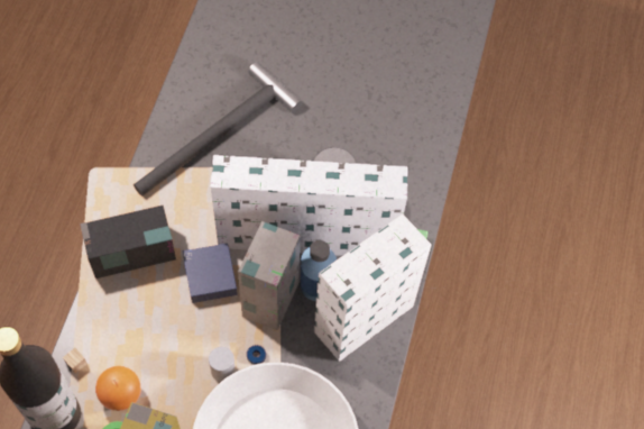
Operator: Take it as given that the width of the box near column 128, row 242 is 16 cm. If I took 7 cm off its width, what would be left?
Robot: It works out to 9 cm.
